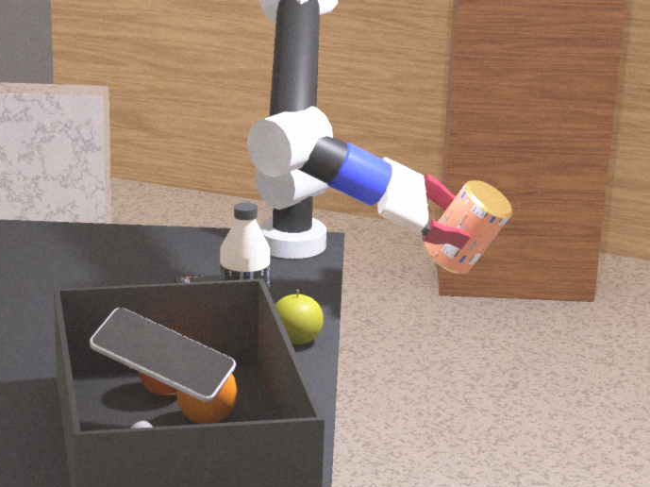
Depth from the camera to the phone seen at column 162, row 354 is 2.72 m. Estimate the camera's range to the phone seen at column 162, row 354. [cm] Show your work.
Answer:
Depth = 272.0 cm (from the question)
Answer: 272.0 cm
